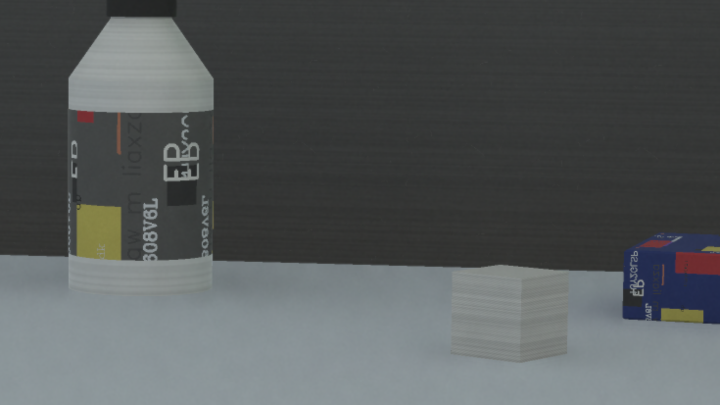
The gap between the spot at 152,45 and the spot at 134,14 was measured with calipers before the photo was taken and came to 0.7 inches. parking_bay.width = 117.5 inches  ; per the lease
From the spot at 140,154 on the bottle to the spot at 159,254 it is 1.9 inches.
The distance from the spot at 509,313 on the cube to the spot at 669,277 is 5.8 inches.
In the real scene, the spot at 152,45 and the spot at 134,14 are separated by 0.7 inches, point to point.
